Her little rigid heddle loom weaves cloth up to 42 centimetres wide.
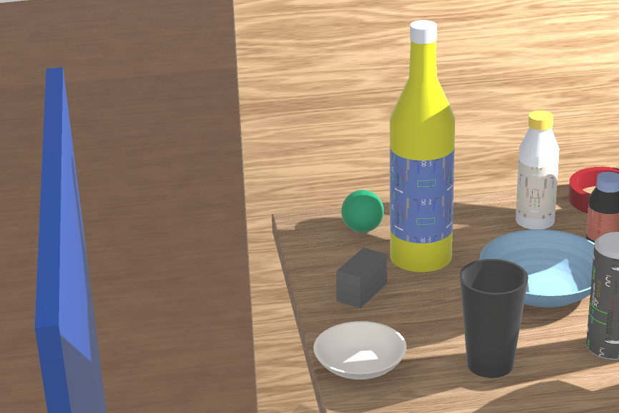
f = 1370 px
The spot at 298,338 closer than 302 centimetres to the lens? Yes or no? Yes.
